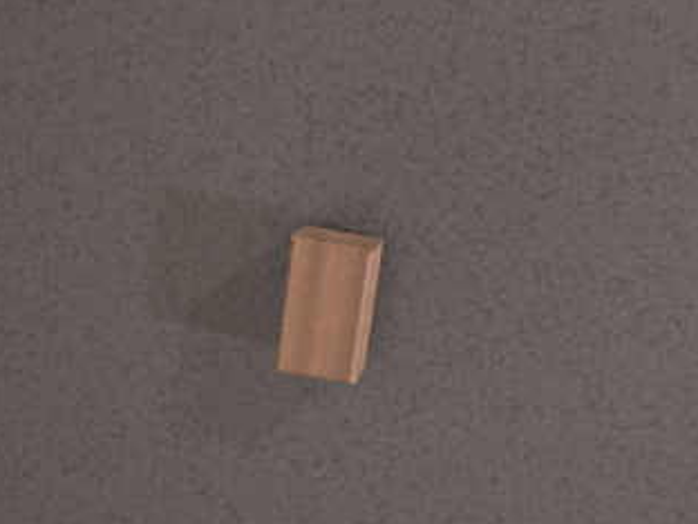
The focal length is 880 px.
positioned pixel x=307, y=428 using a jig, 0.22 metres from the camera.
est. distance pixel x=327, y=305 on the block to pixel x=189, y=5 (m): 0.07
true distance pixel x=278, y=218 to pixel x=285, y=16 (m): 0.05
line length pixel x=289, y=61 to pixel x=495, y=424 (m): 0.1
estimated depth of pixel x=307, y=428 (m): 0.22
